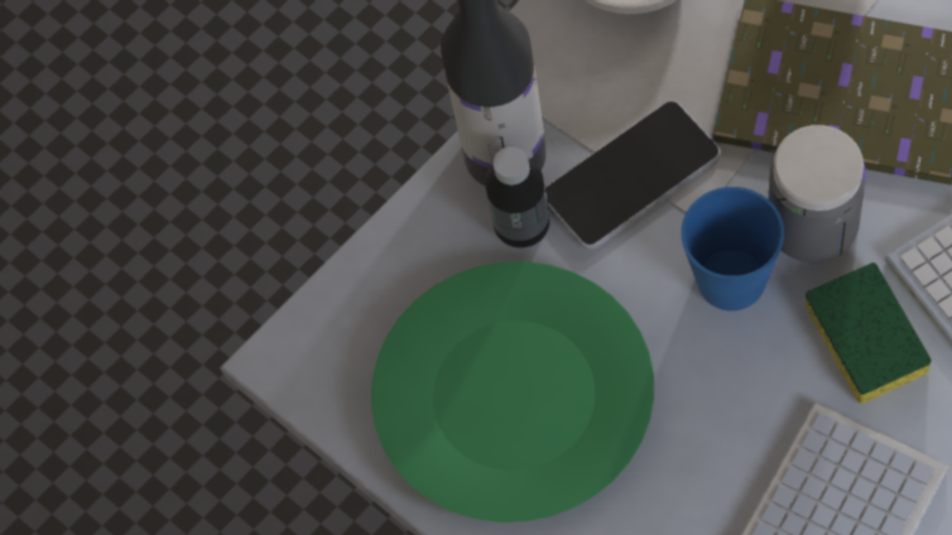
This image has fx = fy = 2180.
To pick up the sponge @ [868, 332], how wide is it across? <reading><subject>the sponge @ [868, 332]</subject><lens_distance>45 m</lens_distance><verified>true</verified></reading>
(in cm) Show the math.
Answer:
45 m can't be right, so I'll go by the picture.
Depth ~ 191.6 cm
Edges: (830, 353), (903, 312)
Size in pixels = sqrt((903 - 830)**2 + (353 - 312)**2) = 84 px
True size = depth * size in pixels / focal length = 191.6 * 84 / 2180 = 7.4 cm
